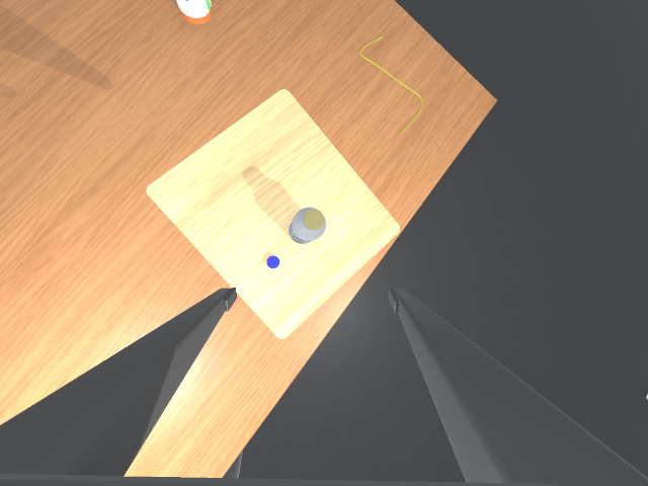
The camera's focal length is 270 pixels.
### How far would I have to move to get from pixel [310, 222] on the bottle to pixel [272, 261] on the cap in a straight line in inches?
6.9 inches

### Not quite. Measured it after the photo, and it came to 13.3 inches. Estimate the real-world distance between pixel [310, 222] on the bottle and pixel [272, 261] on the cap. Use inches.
13.3 inches

